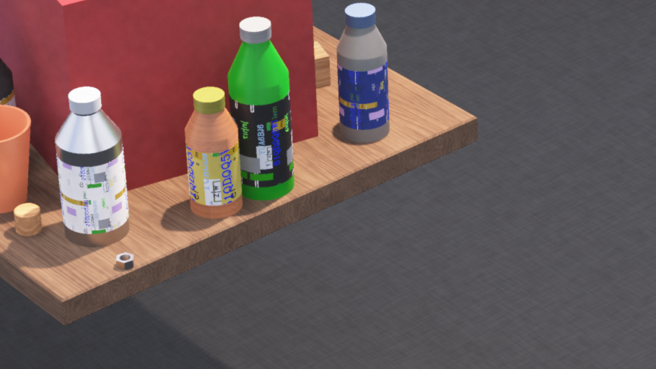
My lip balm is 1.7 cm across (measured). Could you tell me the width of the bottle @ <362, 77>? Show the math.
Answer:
Depth ≈ 289.6 cm
Edges: (338, 73), (387, 71)
Apparent size = √((387 - 338)² + (73 - 71)²) = 49 px
Focal length ≈ 2910 px
Real size = depth · apparent size / focal length = 289.6 · 49 / 2910 = 4.9 cm
